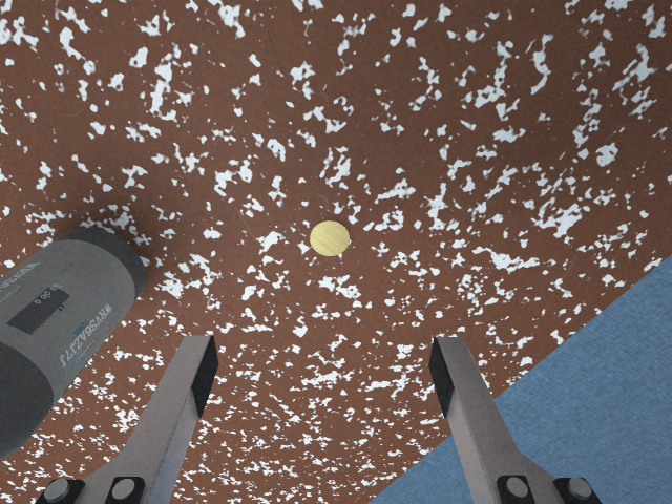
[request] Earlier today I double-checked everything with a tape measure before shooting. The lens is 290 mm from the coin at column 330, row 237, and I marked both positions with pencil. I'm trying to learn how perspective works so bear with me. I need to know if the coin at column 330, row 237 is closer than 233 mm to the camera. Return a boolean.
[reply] False
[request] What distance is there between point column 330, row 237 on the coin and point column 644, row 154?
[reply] About 222 mm.
